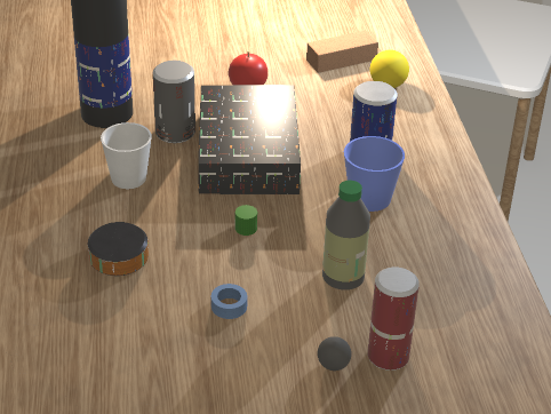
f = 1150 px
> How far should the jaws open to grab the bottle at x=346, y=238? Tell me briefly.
Just about 0.06 m.
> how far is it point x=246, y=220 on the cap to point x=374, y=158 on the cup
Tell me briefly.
0.23 m or so.
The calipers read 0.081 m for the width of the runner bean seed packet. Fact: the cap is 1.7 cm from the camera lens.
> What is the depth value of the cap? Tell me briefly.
That 1.7 cm doesn't fit this picture. I'd estimate 1.66 m.
